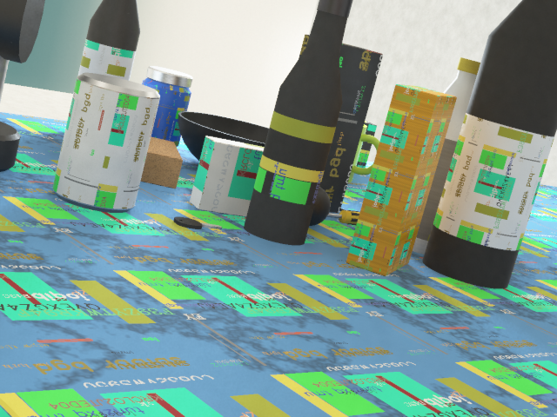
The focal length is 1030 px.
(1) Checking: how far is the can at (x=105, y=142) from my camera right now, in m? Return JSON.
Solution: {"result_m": 0.878}
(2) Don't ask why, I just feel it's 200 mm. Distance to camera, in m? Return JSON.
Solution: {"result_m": 0.878}
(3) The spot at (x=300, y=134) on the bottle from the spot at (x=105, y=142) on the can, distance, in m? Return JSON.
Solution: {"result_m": 0.176}
